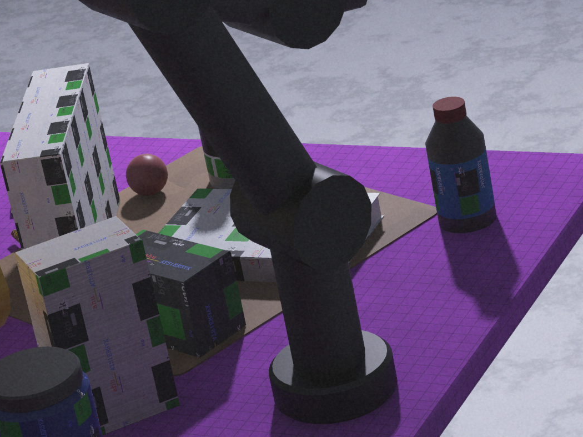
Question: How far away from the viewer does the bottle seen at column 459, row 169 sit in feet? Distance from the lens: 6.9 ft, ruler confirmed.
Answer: The depth is 6.9 ft.

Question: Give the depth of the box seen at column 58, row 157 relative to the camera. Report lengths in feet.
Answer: 6.9 ft from the camera.

